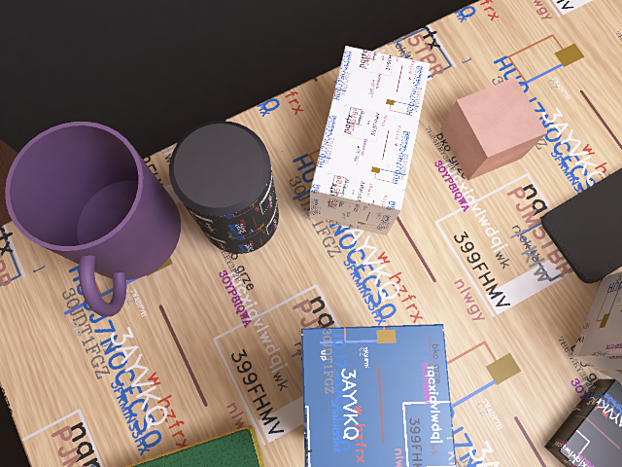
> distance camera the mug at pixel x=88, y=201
0.465 meters
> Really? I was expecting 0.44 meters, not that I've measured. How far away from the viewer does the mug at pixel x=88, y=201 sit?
0.465 meters
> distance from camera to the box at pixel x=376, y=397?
0.252 meters
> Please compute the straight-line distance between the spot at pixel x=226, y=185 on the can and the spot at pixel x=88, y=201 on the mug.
0.182 meters
